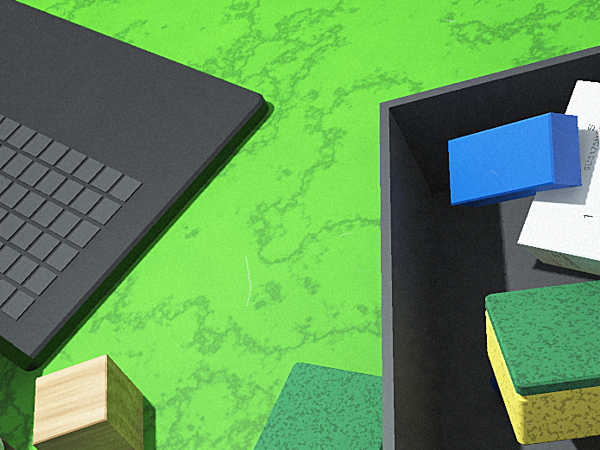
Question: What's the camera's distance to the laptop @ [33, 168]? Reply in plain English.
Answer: Relative to the camera, the laptop @ [33, 168] sits at a depth of 86.4 centimeters.

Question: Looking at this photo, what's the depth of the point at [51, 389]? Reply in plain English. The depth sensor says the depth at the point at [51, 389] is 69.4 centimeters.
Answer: The distance between the lens and the point at [51, 389] is 69.4 centimeters.

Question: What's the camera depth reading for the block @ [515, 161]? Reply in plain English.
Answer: The scene depth at the block @ [515, 161] is 60.8 centimeters.

